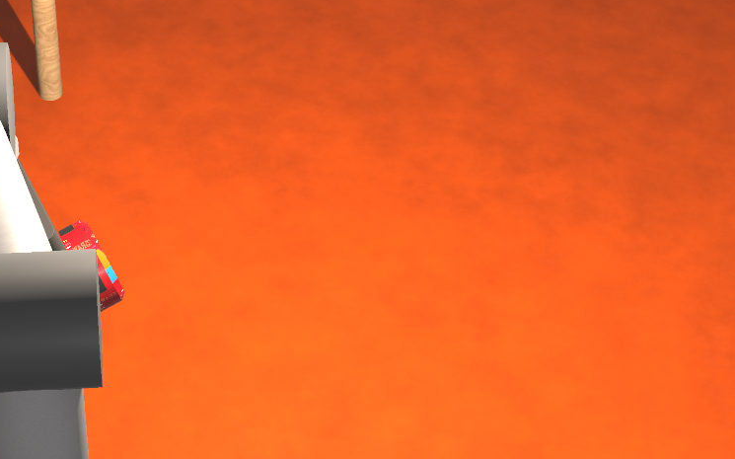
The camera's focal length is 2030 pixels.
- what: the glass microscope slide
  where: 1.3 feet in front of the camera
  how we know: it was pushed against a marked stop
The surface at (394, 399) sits 6.9 feet from the camera.
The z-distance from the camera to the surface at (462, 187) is 7.7 feet.
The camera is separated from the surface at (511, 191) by 7.7 feet.
